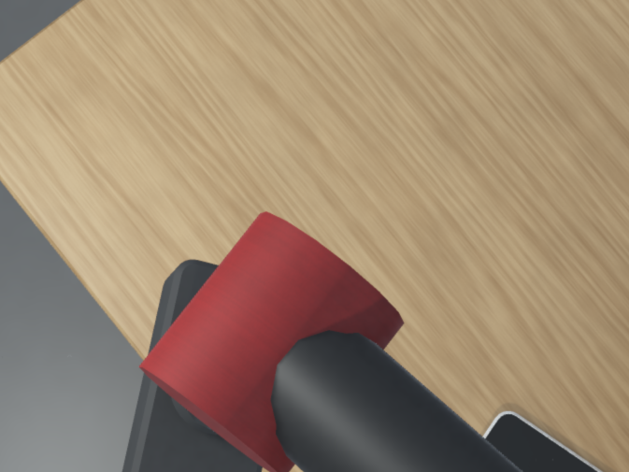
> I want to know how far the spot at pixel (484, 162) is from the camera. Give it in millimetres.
About 1550 millimetres.
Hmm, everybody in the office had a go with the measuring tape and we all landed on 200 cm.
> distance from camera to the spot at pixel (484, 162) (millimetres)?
2000 millimetres from the camera.
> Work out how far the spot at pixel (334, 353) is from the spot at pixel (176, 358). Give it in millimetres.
I get 82 millimetres.
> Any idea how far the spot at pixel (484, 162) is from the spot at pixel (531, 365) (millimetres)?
It comes to 185 millimetres.
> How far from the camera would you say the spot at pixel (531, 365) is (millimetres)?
1967 millimetres.
